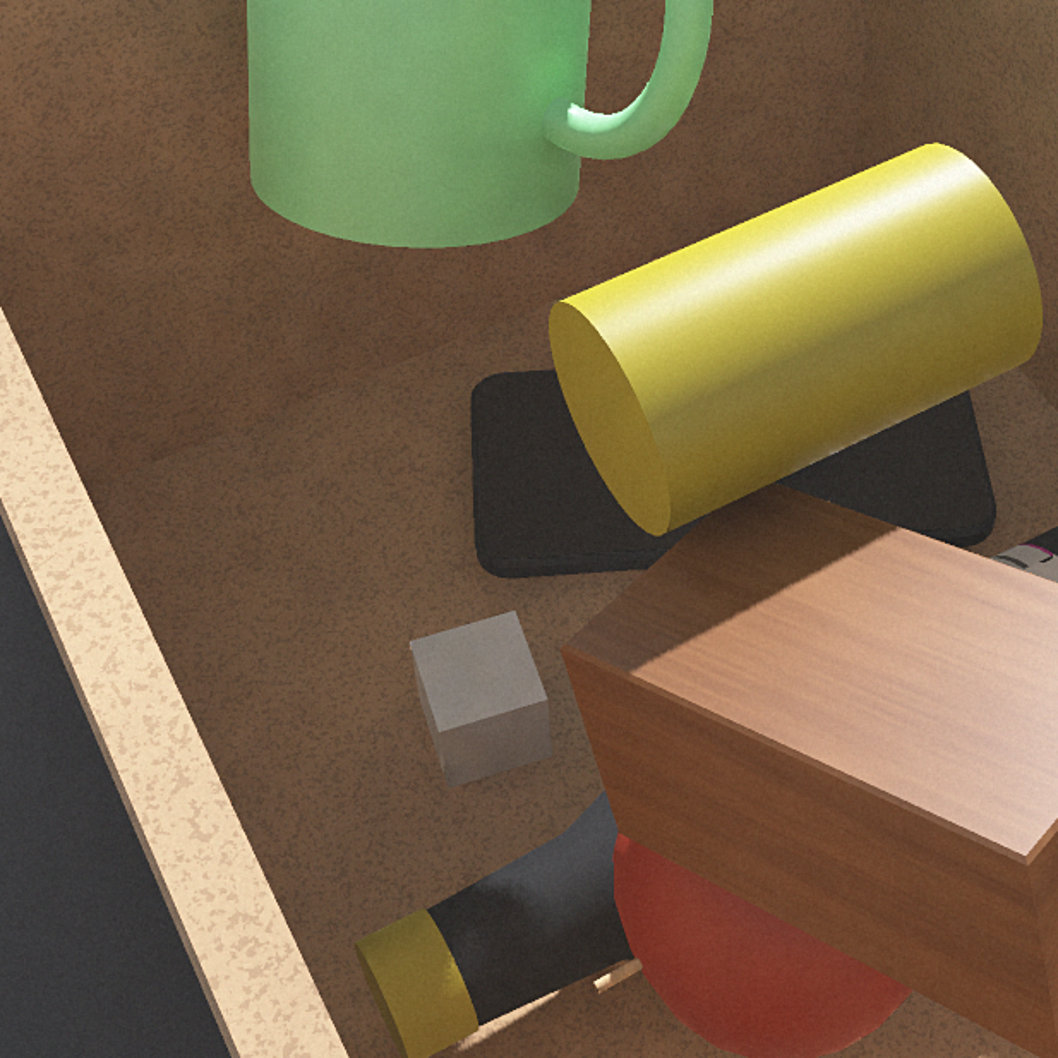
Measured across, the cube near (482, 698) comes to 3 centimeters.
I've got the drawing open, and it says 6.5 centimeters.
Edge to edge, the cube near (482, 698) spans 6.5 centimeters.
